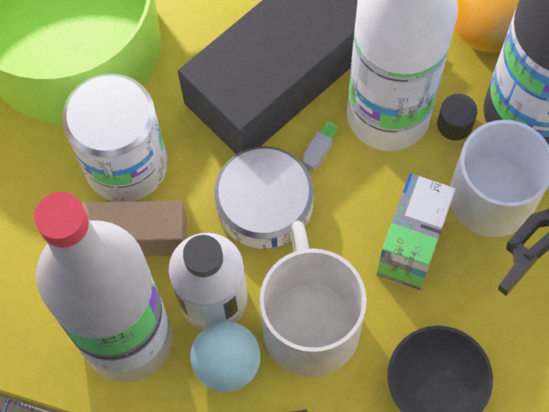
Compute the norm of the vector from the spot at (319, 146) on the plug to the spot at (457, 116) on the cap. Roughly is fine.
5 inches.
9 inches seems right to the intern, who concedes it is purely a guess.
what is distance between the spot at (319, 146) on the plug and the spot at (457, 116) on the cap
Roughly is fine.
5 inches.
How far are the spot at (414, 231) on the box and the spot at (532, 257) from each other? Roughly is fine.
4 inches.
